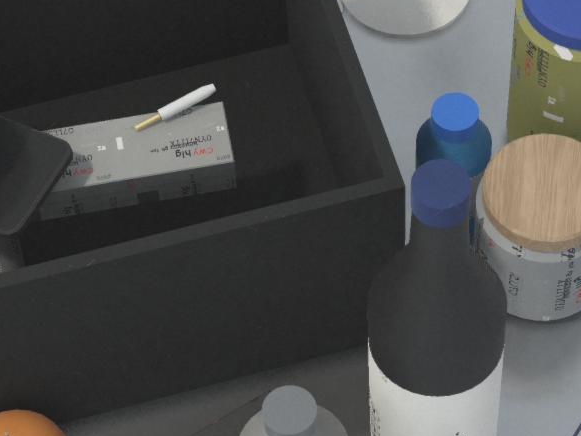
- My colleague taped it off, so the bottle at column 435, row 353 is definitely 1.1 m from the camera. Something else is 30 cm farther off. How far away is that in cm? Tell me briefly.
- Going by the figure you gave, it's 140 cm.
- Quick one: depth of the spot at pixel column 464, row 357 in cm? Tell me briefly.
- That's 110.4 cm.
